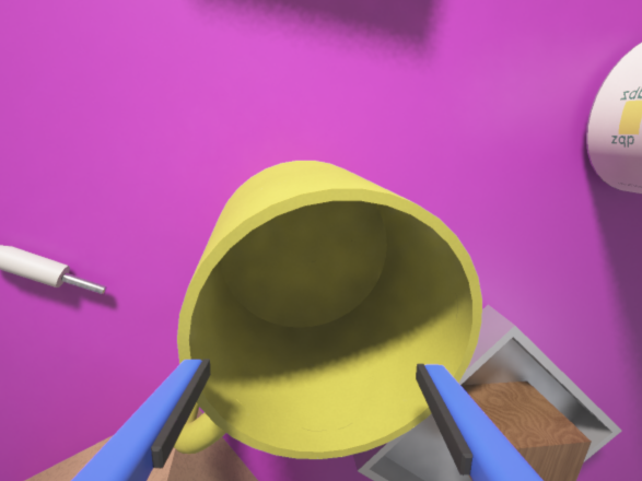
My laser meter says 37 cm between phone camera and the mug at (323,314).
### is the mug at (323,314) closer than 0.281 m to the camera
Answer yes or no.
no

